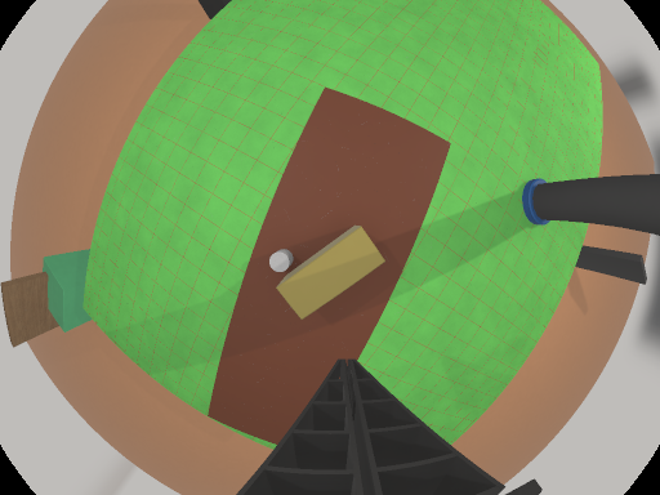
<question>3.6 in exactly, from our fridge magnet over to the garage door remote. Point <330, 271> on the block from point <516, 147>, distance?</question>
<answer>~16.5 in</answer>
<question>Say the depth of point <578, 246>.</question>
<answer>~13.8 in</answer>
